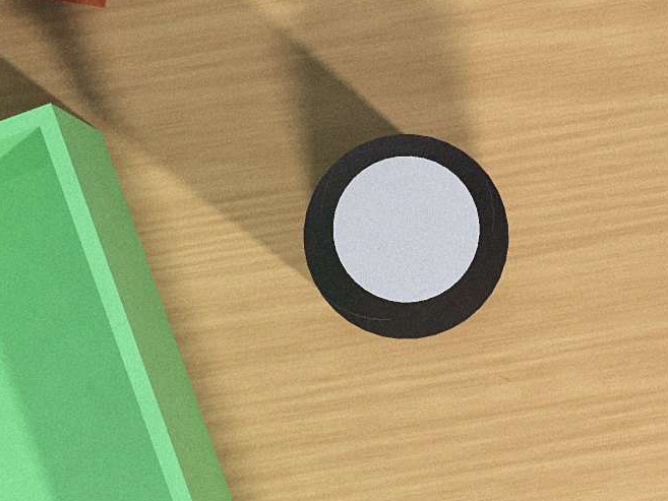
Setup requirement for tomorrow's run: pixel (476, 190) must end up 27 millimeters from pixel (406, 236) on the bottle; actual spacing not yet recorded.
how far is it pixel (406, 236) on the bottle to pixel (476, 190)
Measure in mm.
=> Just about 34 millimeters.
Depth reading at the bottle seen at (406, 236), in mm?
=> Around 390 millimeters.
